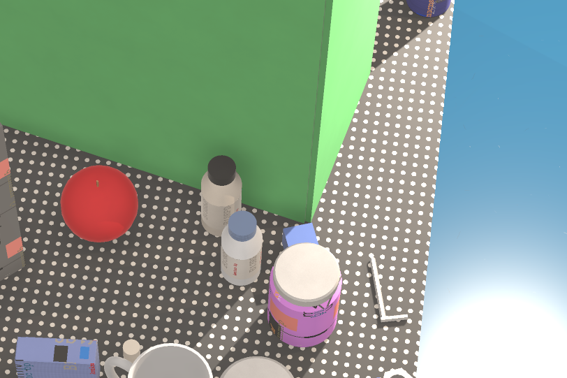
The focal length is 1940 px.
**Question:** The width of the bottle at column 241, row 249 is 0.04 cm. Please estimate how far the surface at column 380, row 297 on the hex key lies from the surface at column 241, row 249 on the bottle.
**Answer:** 0.17m

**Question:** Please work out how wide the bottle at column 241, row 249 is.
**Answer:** That 0.04 cm doesn't fit this picture. I'd estimate 0.04m.

